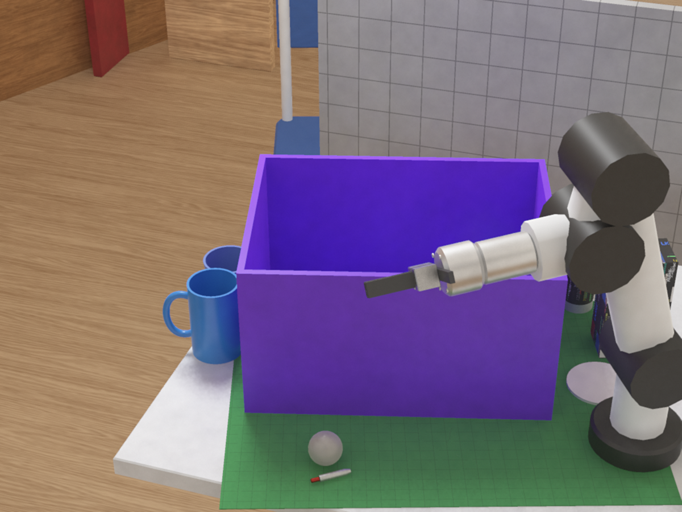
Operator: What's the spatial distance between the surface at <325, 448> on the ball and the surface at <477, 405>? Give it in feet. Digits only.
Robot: 0.7
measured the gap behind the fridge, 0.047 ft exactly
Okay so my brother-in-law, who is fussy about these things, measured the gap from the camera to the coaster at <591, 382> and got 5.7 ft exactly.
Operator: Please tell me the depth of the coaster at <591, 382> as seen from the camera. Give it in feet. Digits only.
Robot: 5.7
